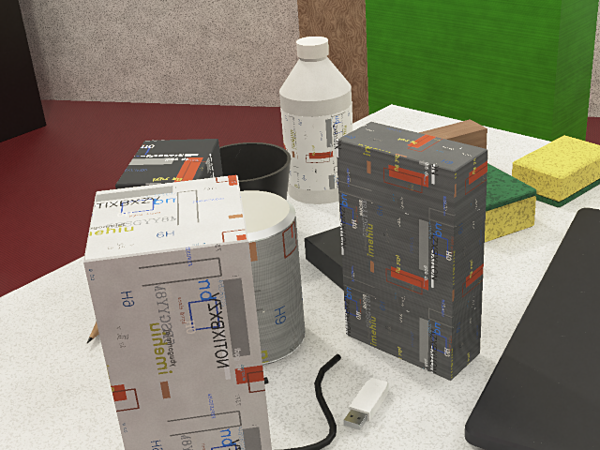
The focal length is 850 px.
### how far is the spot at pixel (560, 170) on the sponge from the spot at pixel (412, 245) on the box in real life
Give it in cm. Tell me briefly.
Around 29.8 centimetres.

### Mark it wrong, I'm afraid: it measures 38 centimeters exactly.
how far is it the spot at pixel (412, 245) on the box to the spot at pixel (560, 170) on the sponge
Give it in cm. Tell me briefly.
Straight line: 38 centimetres.

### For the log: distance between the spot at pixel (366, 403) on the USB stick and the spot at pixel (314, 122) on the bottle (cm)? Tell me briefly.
41 centimetres

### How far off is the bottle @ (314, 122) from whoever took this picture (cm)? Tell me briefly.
101.6 centimetres from the camera.

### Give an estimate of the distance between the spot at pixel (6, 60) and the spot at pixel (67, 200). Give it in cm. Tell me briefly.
Straight line: 108.8 centimetres.

